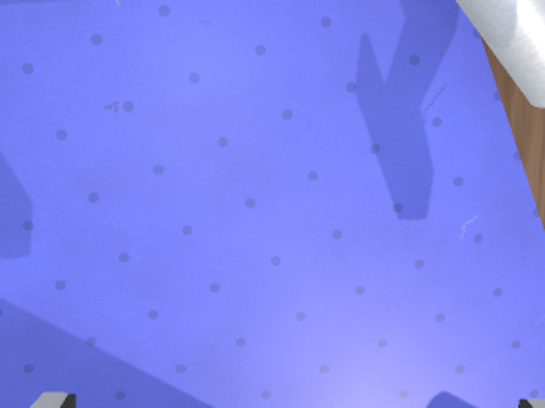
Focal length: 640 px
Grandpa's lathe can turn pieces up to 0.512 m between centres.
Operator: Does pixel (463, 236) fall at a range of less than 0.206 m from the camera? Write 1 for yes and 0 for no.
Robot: 1
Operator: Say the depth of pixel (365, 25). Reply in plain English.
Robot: About 0.151 m from the camera.
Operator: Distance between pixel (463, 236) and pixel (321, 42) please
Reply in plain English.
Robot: ~0.064 m
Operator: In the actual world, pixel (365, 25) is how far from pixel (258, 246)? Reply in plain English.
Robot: Estimated: 0.062 m.
